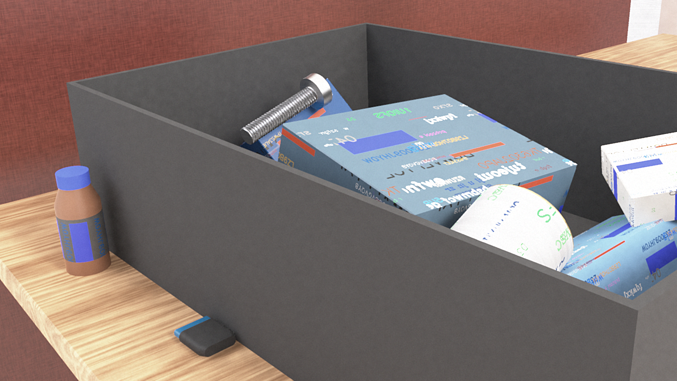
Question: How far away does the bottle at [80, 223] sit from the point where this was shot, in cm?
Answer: About 72.7 centimetres.

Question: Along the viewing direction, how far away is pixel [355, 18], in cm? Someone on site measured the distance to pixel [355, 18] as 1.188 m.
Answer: 118.8 centimetres.

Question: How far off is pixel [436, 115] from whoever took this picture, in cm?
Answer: About 63.5 centimetres.

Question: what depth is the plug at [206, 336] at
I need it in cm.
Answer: About 57.1 centimetres.

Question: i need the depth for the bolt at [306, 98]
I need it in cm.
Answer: About 76.9 centimetres.

